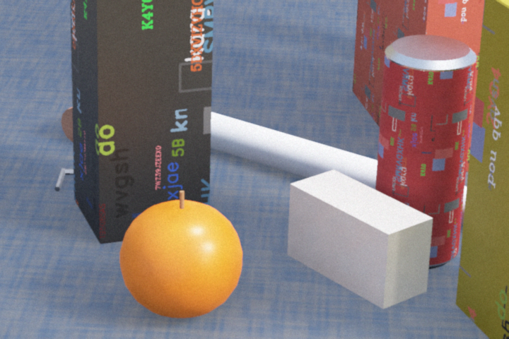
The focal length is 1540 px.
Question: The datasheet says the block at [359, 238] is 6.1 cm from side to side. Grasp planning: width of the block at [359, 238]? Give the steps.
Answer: Real span = 6.1 cm (given)
There's nothing to calculate: the width is 6.1 cm.
